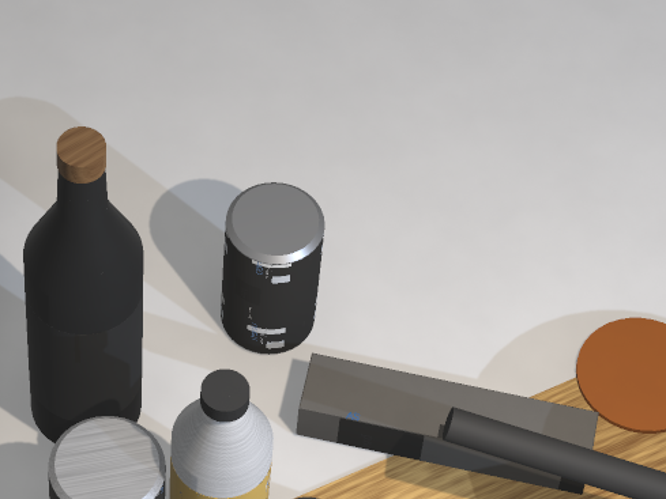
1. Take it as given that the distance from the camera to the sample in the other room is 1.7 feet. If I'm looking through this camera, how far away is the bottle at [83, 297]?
5.5 feet
